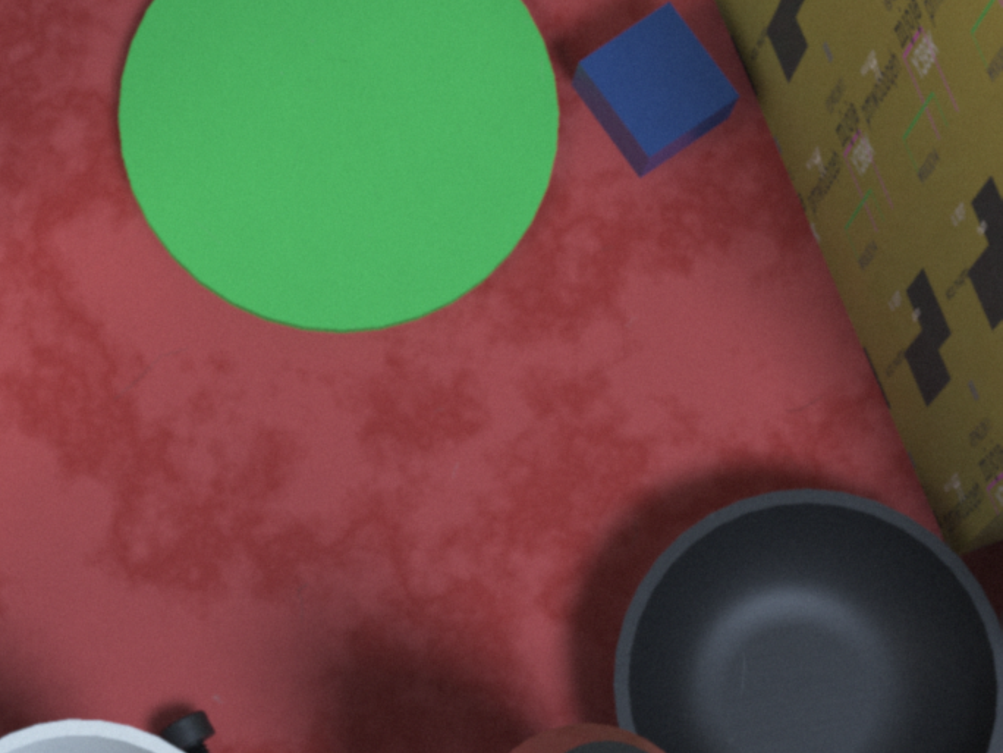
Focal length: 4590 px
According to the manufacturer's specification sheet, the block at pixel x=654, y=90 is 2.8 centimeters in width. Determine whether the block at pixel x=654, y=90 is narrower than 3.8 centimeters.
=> Yes.
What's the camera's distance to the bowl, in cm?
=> Approximately 98.9 centimeters.
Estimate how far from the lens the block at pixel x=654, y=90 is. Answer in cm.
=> Approximately 100.2 centimeters.
